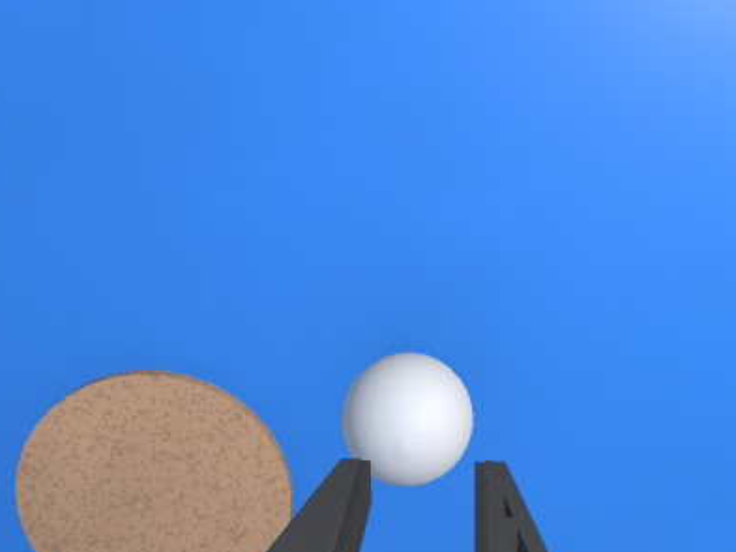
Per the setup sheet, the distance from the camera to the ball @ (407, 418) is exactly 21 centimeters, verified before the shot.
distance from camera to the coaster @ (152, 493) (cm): 26
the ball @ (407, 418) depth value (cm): 21
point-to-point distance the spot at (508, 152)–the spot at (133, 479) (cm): 16
